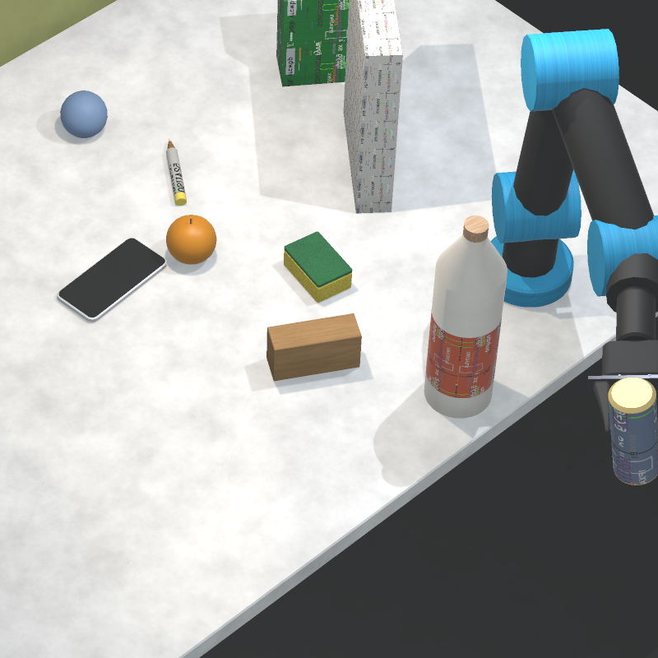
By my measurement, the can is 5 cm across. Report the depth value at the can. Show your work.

True size = 5.0 cm (from the question)
Opposite edges: (611, 432), (657, 429)
Apparent size = sqrt((657 - 611)^2 + (432 - 429)^2) = 46 px
Focal length ≈ 2500 px
Depth = focal length * true size / apparent size = 2500 * 5.0 / 46 = 271.7 cm
